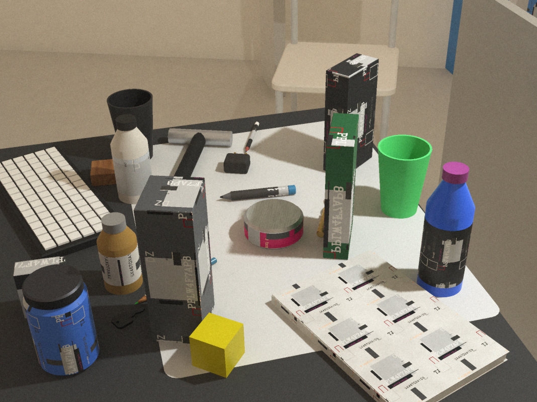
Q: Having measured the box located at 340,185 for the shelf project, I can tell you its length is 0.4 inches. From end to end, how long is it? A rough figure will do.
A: It looks closer to 8 inches, so I'd double-check that 0.4 inches.
